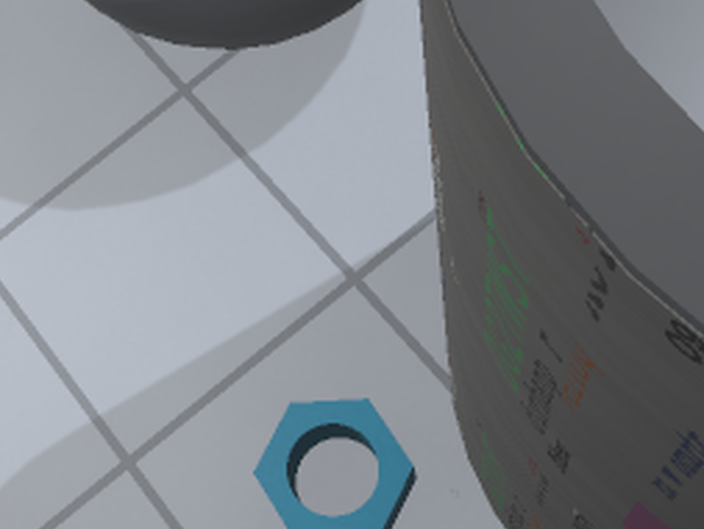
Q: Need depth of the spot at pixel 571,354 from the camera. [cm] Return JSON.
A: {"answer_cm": 6.8}
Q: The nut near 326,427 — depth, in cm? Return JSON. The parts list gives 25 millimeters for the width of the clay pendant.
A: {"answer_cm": 15.1}
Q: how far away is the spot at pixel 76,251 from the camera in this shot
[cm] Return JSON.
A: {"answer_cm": 16.8}
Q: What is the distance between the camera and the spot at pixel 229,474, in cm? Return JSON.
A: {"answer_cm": 15.7}
